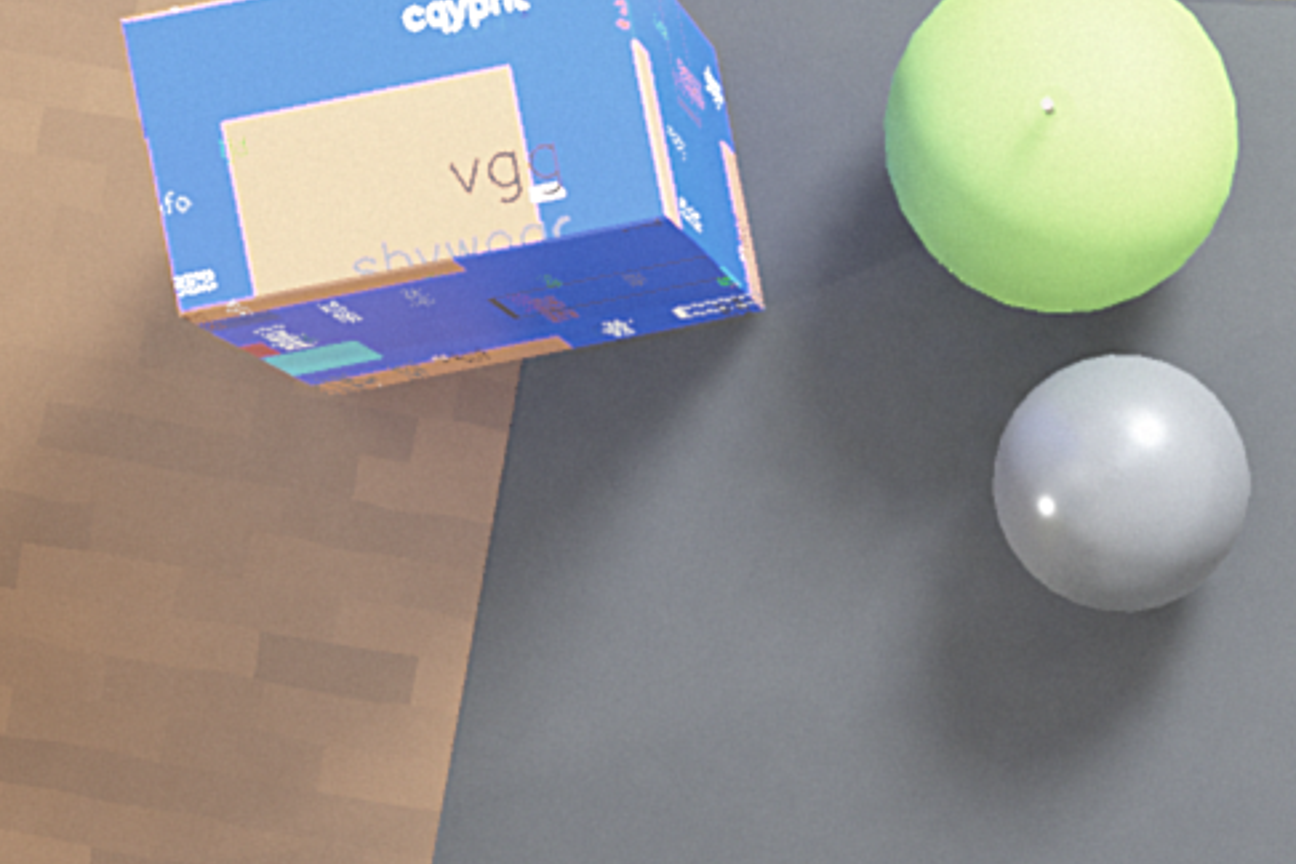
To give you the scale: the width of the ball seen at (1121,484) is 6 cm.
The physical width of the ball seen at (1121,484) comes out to 6 cm.
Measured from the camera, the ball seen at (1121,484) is 136 cm away.
